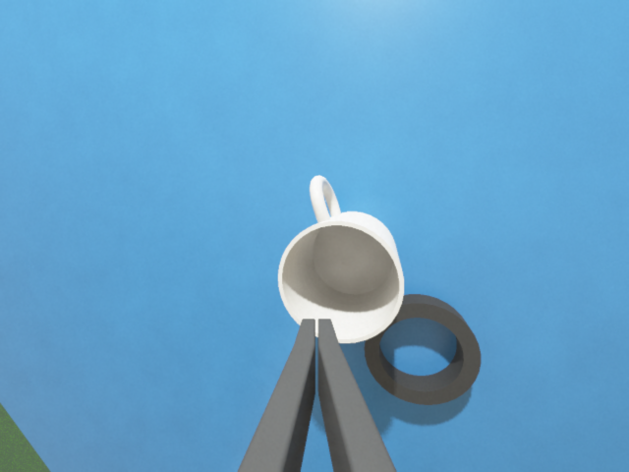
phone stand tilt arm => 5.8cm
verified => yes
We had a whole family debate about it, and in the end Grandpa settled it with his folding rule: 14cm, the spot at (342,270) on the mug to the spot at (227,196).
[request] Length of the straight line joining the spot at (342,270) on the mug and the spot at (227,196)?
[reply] It comes to 14cm.
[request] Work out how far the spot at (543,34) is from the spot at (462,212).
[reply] 13.8cm
